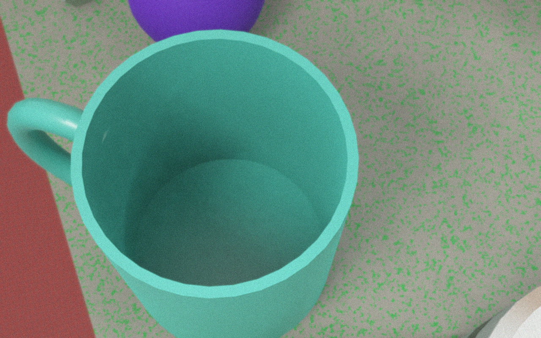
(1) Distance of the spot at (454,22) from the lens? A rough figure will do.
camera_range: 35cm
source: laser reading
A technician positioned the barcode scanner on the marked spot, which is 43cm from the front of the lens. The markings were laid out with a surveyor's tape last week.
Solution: 35cm
